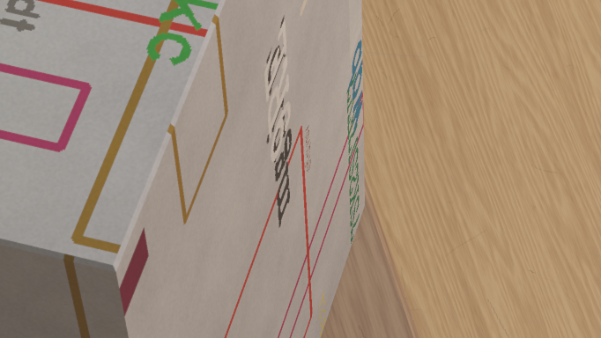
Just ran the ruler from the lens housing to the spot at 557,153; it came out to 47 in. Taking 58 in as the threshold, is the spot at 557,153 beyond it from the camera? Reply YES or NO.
NO
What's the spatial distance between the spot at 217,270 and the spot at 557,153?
31.4 in
